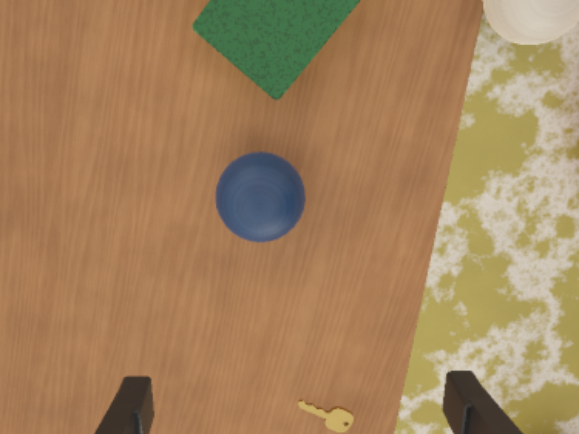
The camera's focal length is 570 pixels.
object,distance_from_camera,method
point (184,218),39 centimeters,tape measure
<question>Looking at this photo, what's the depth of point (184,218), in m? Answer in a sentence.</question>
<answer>Point (184,218) is at a depth of 0.39m.</answer>
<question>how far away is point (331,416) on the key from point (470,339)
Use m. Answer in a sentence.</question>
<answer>A straight line from point (331,416) on the key to point (470,339) would be 0.12m long.</answer>
